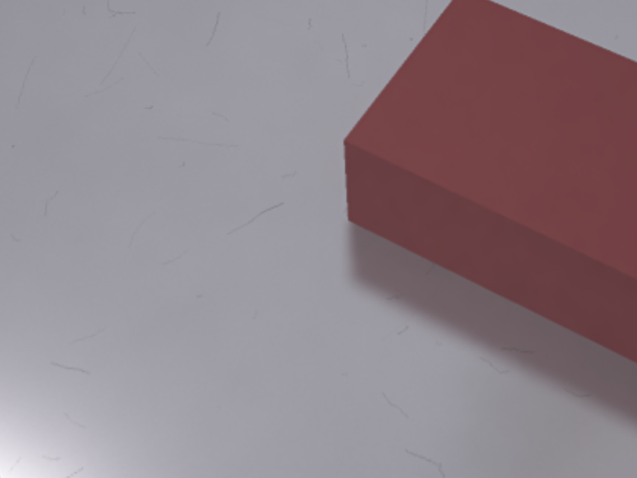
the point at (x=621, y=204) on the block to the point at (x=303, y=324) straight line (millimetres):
75
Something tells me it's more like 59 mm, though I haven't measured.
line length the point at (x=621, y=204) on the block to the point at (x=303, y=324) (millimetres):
75
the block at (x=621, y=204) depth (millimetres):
161
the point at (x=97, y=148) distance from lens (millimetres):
215
